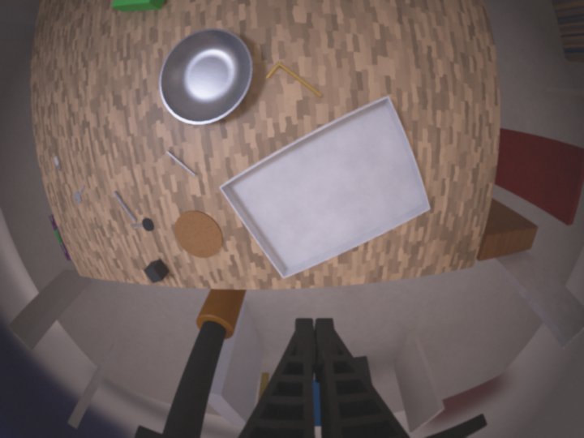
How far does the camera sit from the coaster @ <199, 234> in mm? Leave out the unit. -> 369
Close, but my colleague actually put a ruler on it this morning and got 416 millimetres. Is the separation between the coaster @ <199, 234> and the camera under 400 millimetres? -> no
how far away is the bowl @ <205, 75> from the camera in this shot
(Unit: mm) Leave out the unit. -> 298
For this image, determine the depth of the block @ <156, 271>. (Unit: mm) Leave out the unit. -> 427
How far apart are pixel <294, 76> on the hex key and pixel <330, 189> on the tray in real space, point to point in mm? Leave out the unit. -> 189
